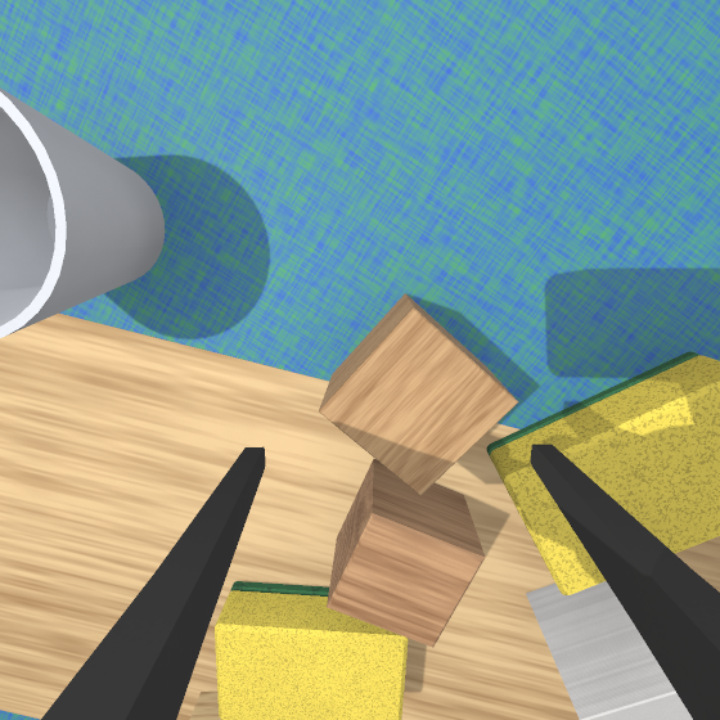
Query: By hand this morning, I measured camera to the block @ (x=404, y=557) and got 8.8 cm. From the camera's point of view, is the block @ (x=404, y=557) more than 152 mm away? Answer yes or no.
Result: No.
